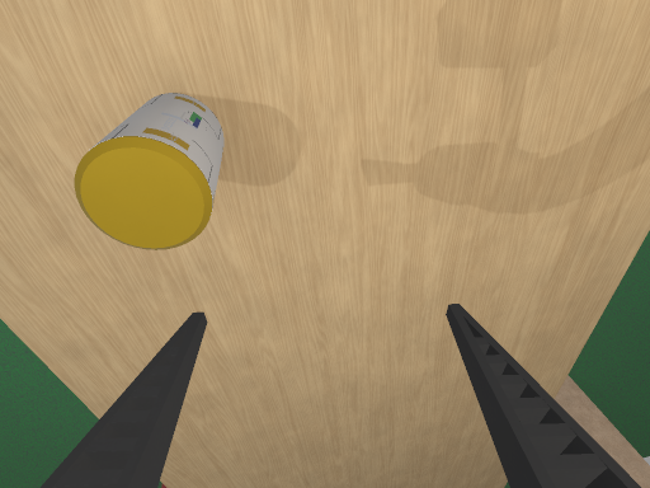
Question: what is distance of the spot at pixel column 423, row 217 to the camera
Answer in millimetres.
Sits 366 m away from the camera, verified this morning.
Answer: It looks closer to 366 mm, so I'd double-check that 366 m.

